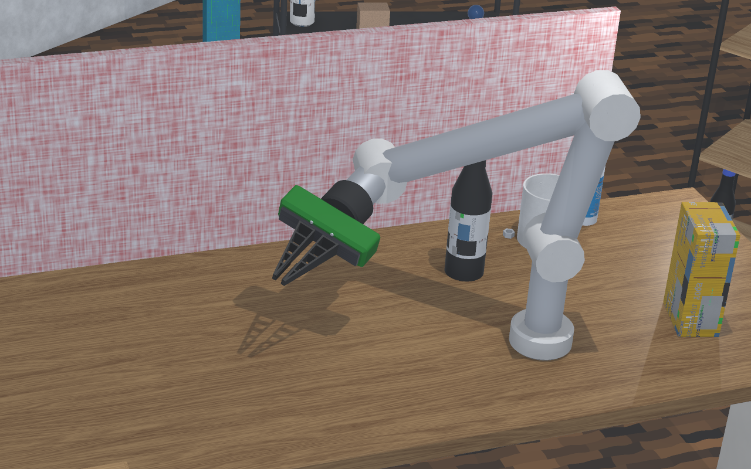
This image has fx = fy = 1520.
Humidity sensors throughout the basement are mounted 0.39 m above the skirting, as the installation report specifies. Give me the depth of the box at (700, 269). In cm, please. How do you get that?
True size ≈ 19.6 cm
Opposite edges: (689, 336), (713, 202)
Size in pixels = √((713 − 689)² + (336 − 202)²) = 136 px
Depth = focal length × true size / size in pixels = 1520 × 19.6 / 136 = 219.1 cm
